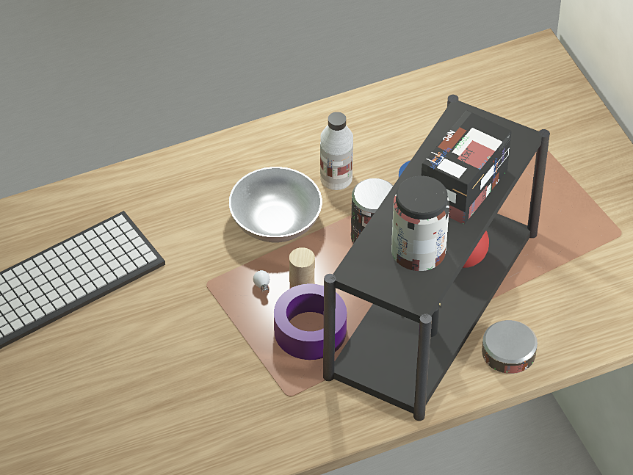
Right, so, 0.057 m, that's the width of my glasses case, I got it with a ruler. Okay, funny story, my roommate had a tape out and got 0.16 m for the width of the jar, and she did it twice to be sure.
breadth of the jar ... 0.16 m
